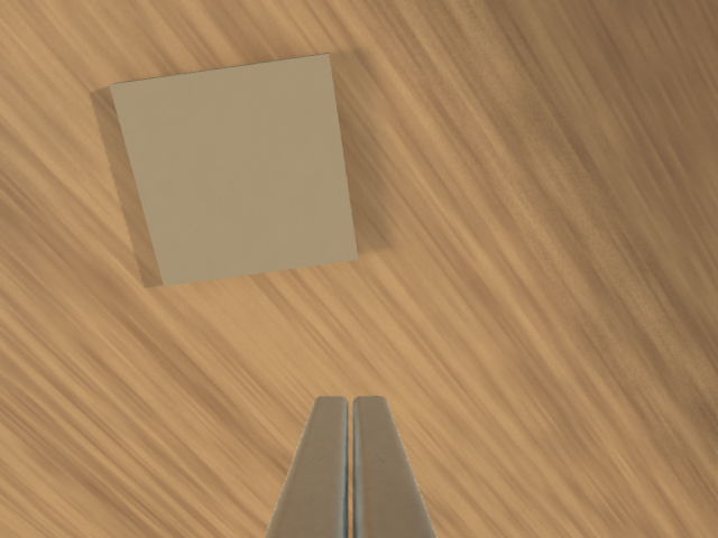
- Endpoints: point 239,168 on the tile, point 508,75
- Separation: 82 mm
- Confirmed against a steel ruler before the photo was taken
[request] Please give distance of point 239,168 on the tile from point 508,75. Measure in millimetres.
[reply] 82 mm.
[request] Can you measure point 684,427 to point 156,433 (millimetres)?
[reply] ~190 mm.
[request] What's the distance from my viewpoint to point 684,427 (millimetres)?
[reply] ~228 mm.
